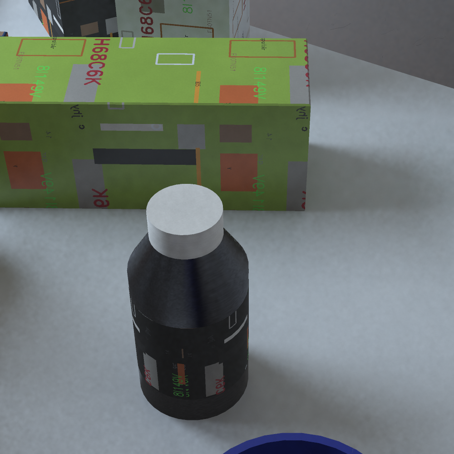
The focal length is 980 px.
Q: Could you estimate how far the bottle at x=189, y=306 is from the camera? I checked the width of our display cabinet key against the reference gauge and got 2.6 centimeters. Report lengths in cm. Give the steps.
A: Physical size ≈ 4.9 cm
Edge pixels: (130, 302), (248, 302)
Apparent size = 248 - 130 = 118 px
Distance from the camera = focal length * physical size / apparent size = 980 * 4.9 / 118 = 40.7 cm
